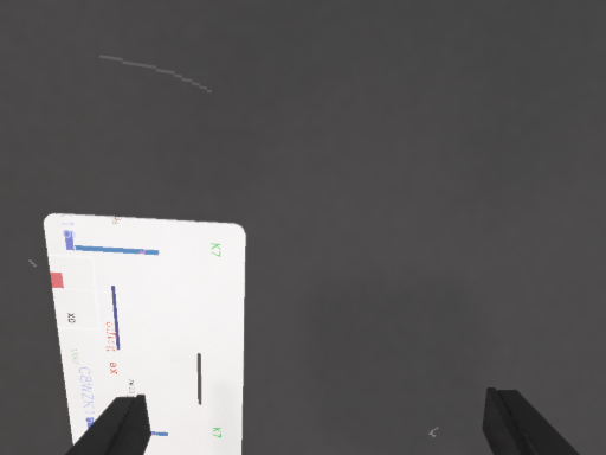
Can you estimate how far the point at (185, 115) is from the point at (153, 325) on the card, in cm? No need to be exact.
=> Roughly 6 centimeters
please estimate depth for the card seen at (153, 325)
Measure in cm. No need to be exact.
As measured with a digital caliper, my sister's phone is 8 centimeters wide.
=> Roughly 15 centimeters
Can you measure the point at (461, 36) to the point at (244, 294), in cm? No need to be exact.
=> Roughly 9 centimeters
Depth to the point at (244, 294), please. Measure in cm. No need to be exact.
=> Roughly 15 centimeters
